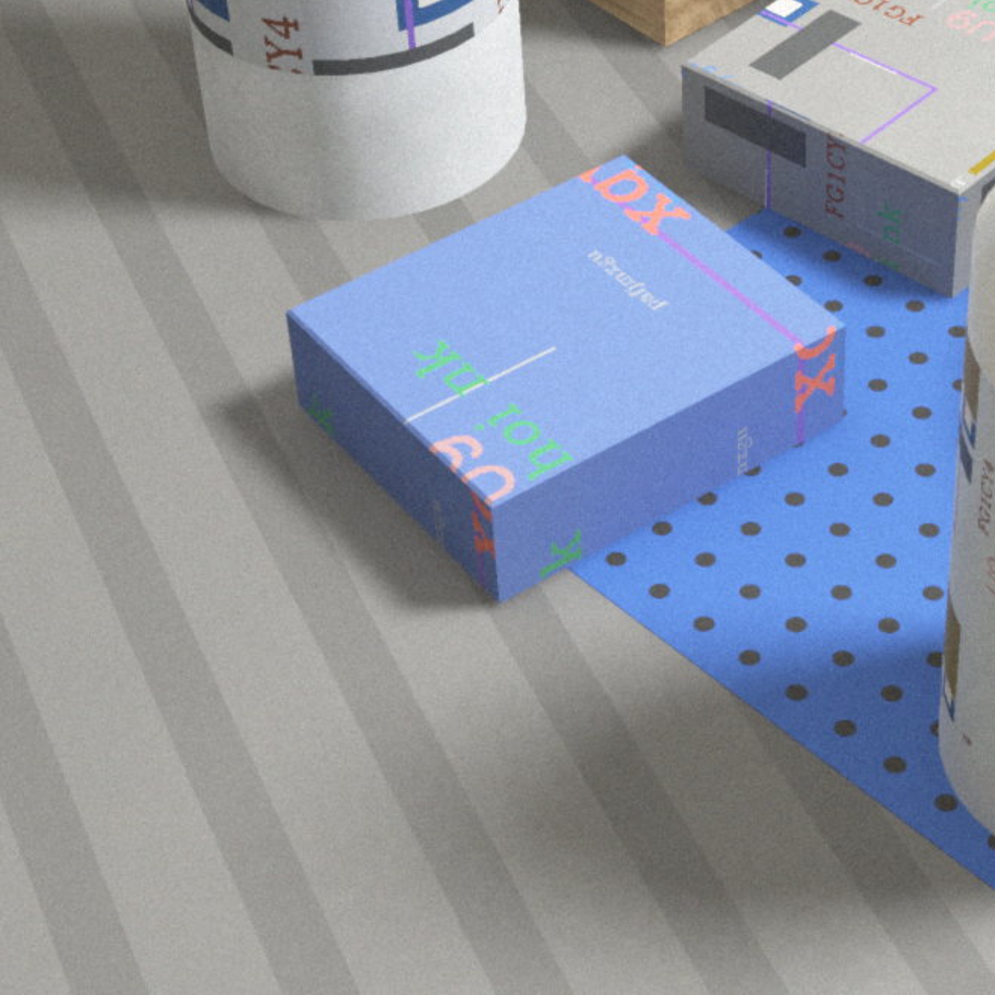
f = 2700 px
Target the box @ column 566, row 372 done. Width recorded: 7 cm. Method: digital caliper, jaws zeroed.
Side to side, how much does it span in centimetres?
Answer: 7
